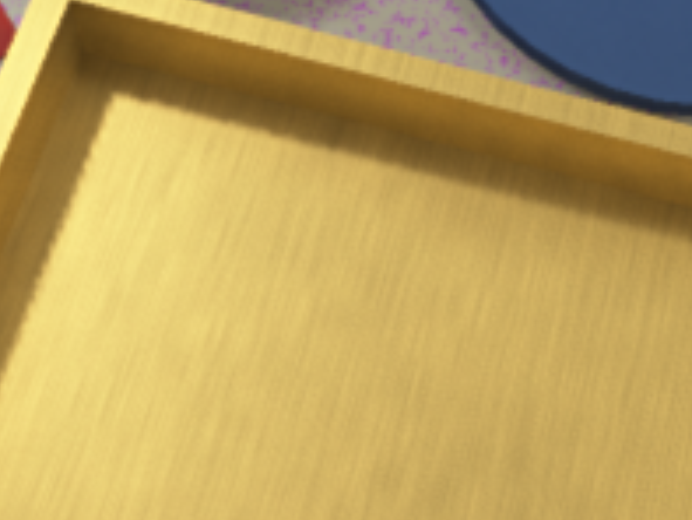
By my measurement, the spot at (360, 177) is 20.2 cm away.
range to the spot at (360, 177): 20.2 cm
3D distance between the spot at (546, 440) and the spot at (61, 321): 6.7 cm
